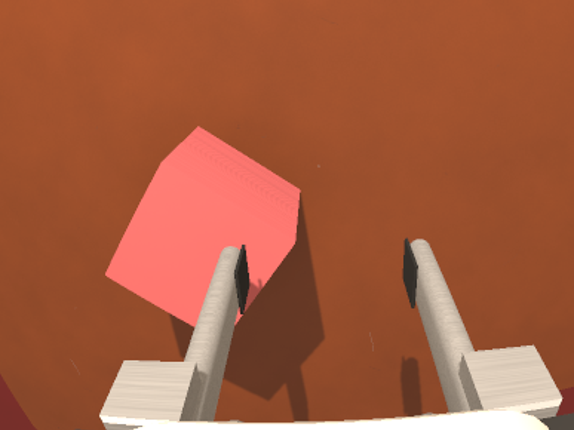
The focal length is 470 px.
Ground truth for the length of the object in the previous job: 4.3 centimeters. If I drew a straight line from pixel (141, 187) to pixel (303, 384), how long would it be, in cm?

15.7

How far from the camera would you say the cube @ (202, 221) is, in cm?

18.1

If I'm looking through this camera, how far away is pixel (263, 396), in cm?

29.5

